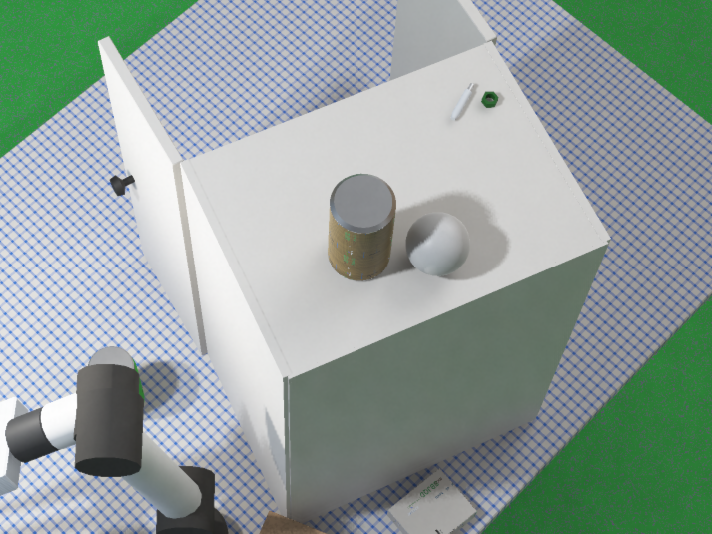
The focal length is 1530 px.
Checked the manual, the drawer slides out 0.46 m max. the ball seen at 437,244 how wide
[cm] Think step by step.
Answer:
Distance from the camera ≈ 156.6 cm
Opposite edges: (415, 266), (461, 220)
Size in pixels = √((461 − 415)² + (266 − 220)²) = 65 px
Physical size = distance from the camera × size in pixels ÷ focal length = 156.6 × 65 ÷ 1530 = 6.7 cm
